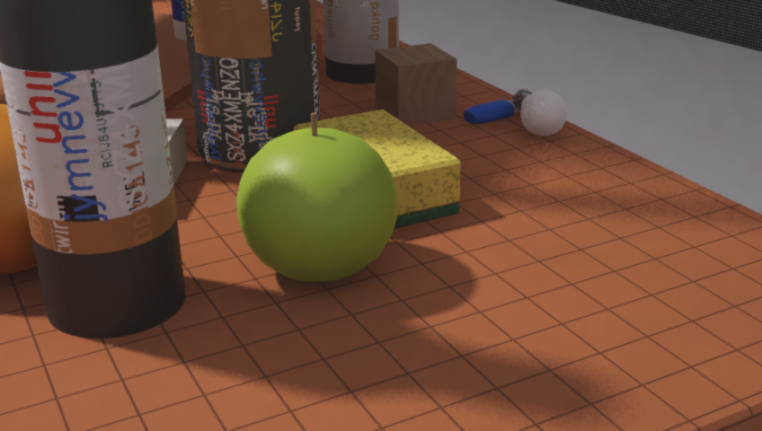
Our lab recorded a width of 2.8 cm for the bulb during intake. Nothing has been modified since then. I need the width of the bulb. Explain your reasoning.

Physical span ≈ 2.8 cm (given)
There's nothing to calculate: the width is 2.8 cm.
